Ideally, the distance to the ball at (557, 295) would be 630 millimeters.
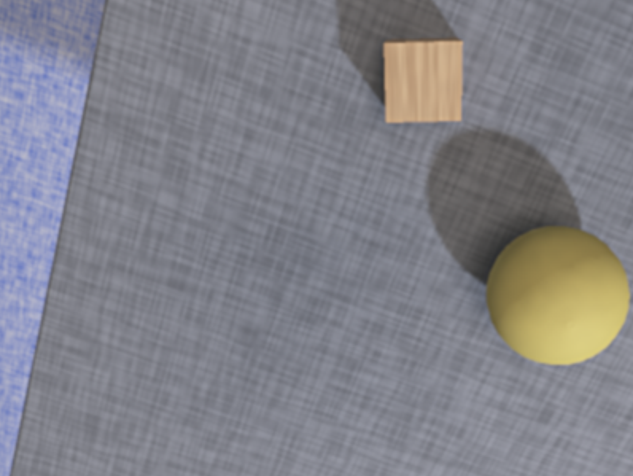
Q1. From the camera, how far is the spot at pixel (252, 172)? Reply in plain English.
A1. Along the camera's viewing axis, the spot at pixel (252, 172) is 360 millimeters out.

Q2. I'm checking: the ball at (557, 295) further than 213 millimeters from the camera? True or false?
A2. True.

